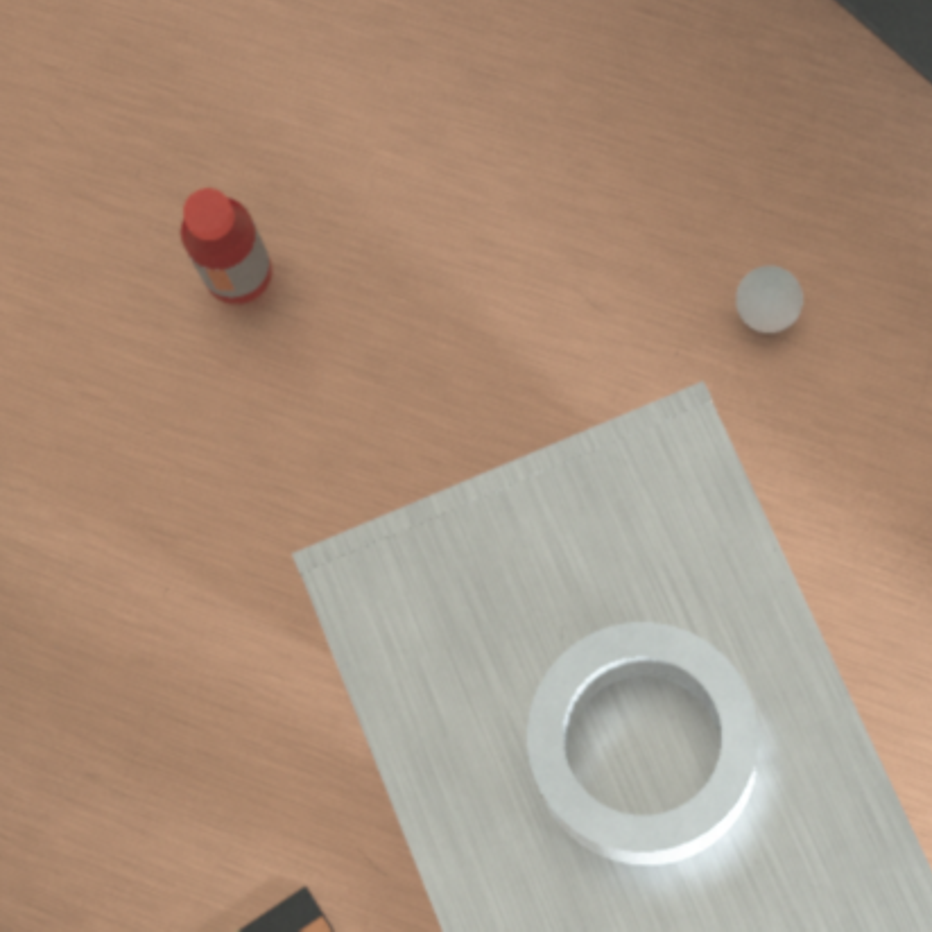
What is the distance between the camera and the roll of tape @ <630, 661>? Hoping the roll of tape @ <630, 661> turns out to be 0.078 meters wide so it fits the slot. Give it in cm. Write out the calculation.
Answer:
True span: about 10.9 cm
Endpoints: (528, 743), (756, 743)
Span in the image = 756 - 528 = 228 px
Focal length: about 2370 px
Depth = focal length * true span / span in the image = 2370 * 10.9 / 228 = 113.3 cm
